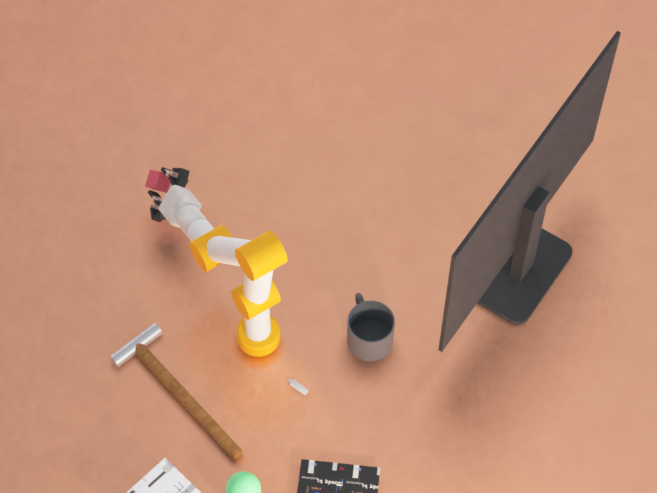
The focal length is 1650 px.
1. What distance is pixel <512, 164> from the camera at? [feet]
11.3 feet
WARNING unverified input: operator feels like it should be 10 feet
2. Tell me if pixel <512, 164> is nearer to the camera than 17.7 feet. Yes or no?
yes
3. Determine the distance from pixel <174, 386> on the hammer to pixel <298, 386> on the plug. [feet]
0.8 feet
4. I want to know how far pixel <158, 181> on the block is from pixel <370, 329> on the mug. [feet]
1.7 feet
